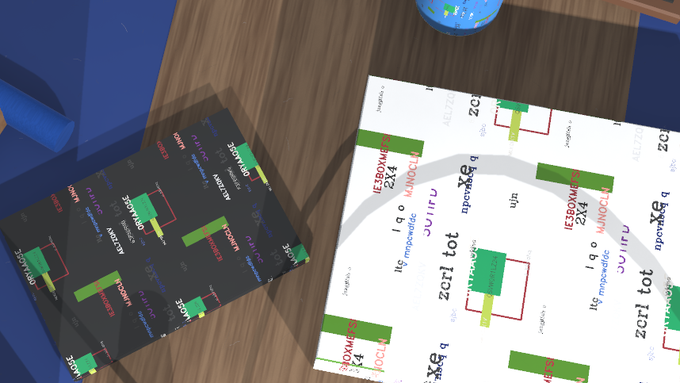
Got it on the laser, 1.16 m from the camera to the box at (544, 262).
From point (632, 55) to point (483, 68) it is 0.14 m.
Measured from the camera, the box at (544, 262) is 1.16 m away.
